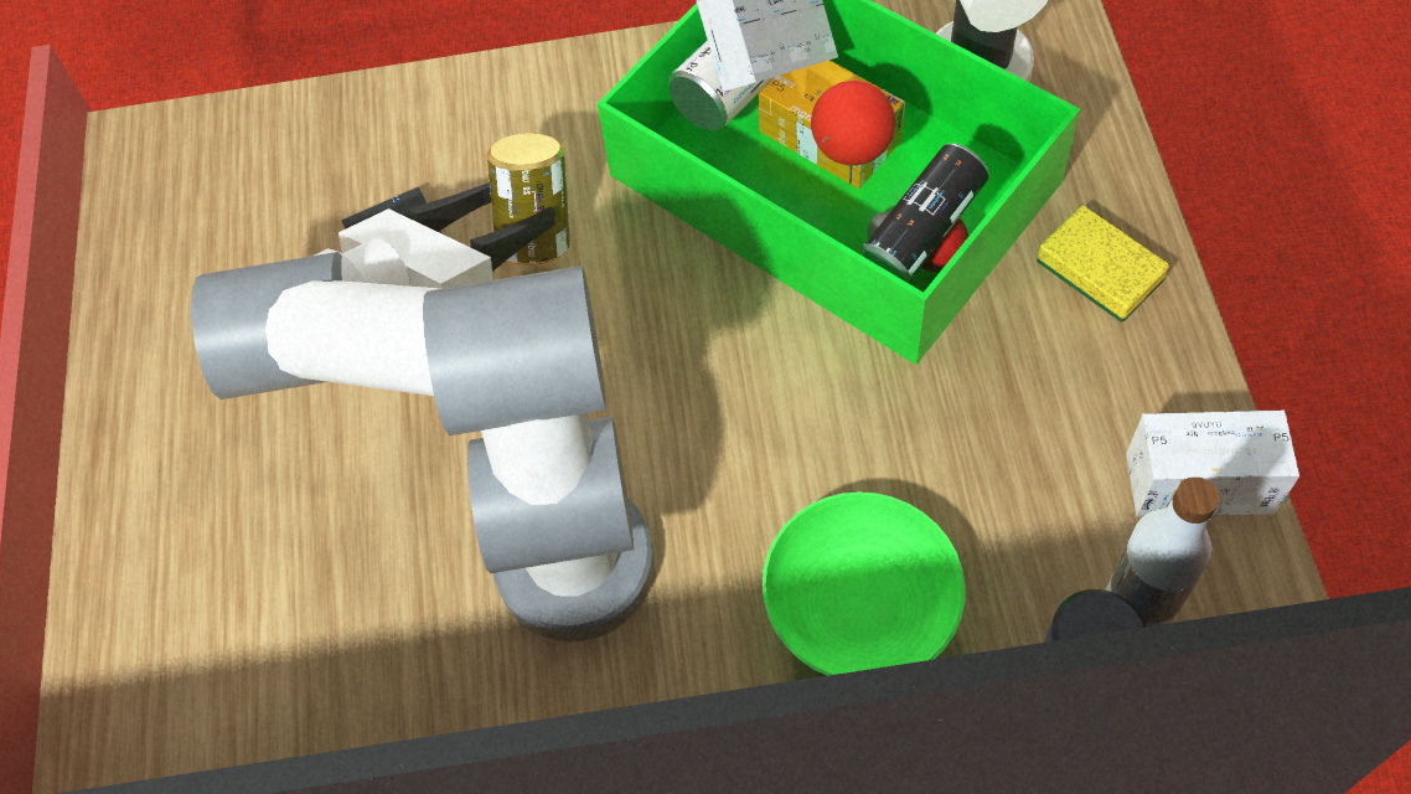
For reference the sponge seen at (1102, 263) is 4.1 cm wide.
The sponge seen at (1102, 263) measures 4.1 cm across.
